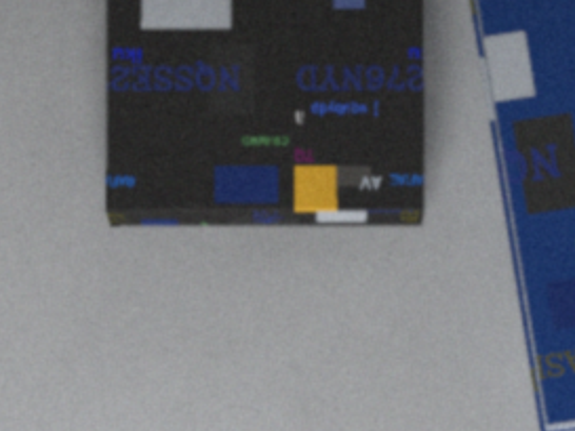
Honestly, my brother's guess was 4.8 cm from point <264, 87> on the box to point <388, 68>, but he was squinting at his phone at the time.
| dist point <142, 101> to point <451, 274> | 10.3 cm |
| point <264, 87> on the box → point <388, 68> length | 3.5 cm |
